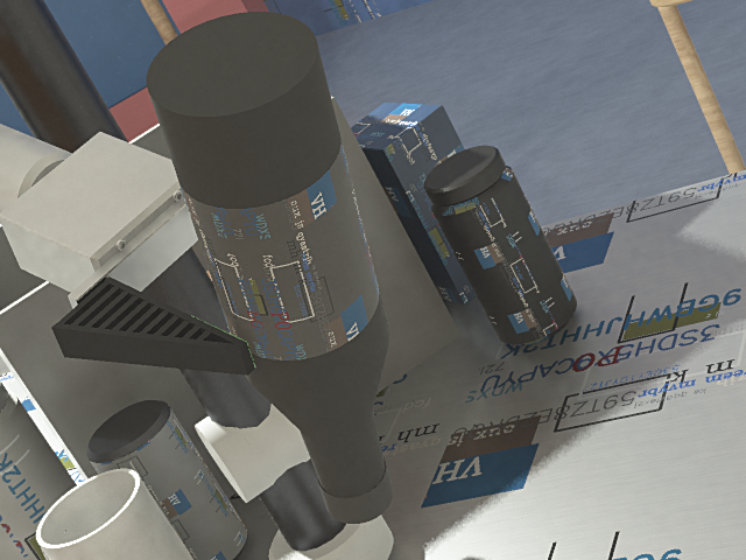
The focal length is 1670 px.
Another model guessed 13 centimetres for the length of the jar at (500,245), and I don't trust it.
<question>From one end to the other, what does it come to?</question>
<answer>15.1 centimetres.</answer>
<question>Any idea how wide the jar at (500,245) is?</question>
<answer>6.5 centimetres.</answer>
